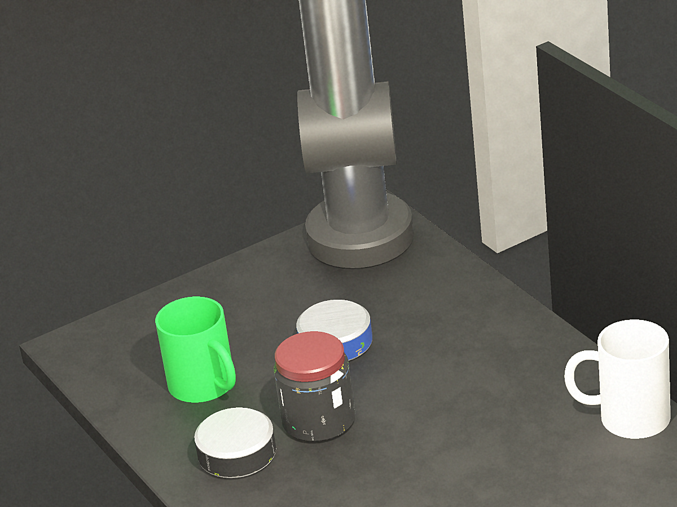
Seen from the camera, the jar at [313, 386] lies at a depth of 2.25 m.
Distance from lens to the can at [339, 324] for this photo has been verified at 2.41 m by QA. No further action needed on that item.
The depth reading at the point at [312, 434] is 2.28 m.
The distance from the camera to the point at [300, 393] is 2.25 m.
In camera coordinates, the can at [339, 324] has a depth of 2.41 m.
